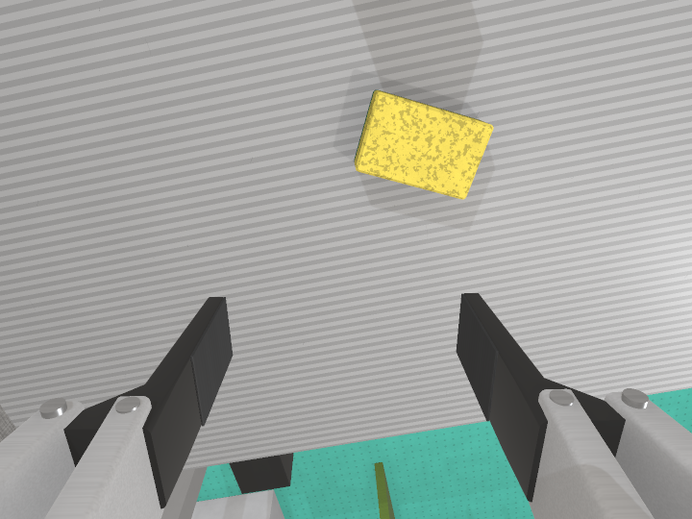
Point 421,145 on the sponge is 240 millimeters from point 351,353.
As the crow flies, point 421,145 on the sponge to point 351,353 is 240 millimeters.
